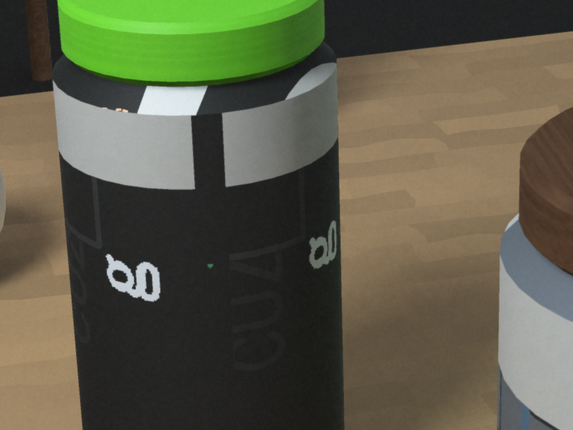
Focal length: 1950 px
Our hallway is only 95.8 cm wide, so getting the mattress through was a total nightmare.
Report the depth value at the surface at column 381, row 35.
279.5 cm
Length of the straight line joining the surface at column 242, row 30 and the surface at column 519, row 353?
11.1 cm
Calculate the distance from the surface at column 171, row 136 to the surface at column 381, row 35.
237.8 cm
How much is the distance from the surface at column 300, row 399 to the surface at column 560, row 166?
13.7 cm
